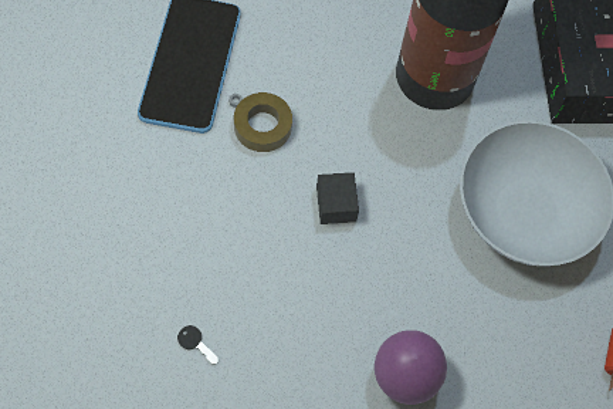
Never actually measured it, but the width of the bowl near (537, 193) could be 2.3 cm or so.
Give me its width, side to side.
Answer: Maybe 15.6 cm.
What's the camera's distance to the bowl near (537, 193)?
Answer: It's 105.2 cm away.
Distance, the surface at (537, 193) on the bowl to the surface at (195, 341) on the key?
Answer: My estimate is 37.6 cm.
